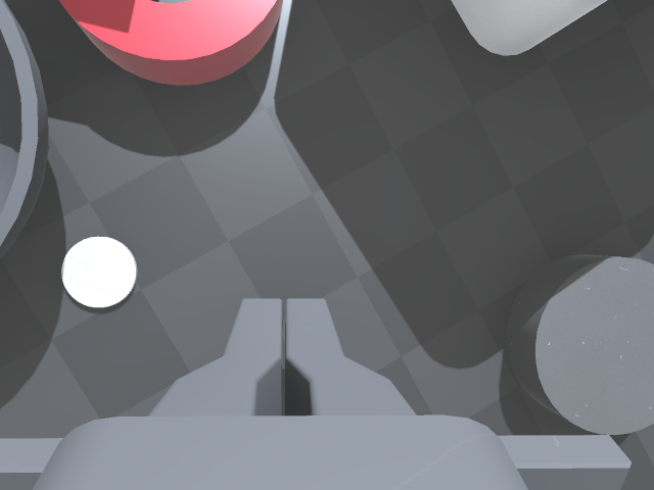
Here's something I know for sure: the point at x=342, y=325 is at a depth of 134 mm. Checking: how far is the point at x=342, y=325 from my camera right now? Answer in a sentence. It's 134 mm, as stated.
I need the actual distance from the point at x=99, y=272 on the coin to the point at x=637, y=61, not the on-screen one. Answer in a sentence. It comes to 170 mm.
